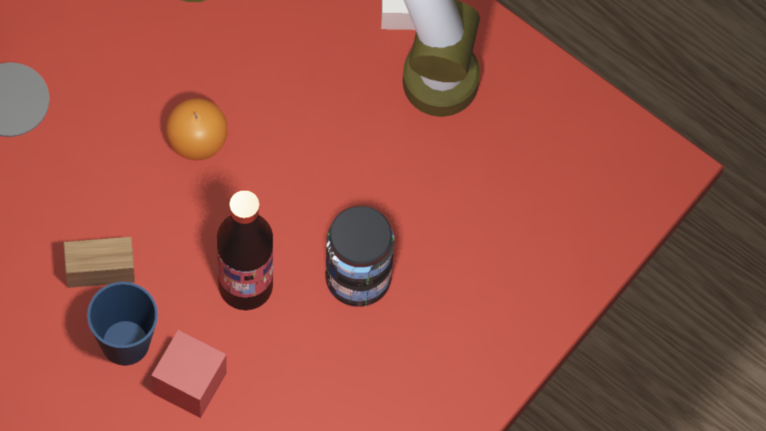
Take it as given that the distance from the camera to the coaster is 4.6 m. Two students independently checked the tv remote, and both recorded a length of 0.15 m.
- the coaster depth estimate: 4.6 m
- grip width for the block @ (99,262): 0.05 m
